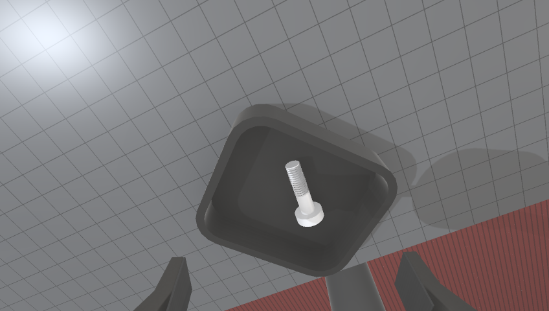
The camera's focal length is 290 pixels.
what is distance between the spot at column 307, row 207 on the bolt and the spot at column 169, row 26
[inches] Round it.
5
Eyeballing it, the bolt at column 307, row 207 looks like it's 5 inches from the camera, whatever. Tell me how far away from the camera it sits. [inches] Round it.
8
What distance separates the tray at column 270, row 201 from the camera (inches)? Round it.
8
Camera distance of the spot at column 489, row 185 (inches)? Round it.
8
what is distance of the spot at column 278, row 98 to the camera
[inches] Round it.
7
